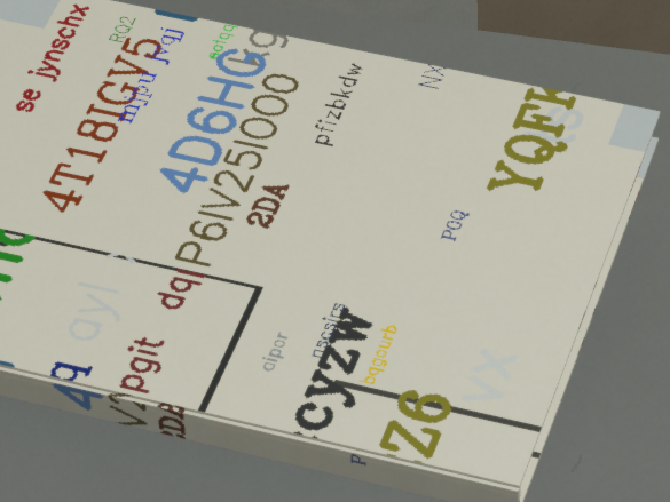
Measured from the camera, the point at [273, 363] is 81 cm away.
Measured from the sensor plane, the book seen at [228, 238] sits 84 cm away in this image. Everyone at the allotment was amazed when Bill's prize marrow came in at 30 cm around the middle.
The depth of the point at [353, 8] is 120 cm.
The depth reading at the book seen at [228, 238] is 84 cm.
